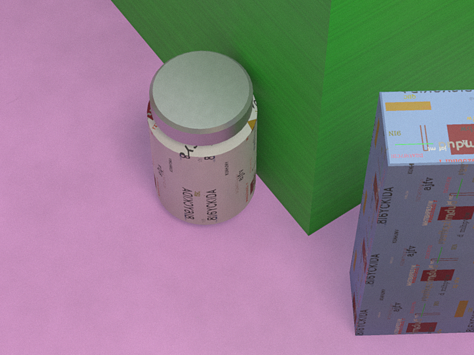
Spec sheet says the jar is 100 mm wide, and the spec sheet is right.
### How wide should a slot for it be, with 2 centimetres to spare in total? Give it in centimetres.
12 centimetres.

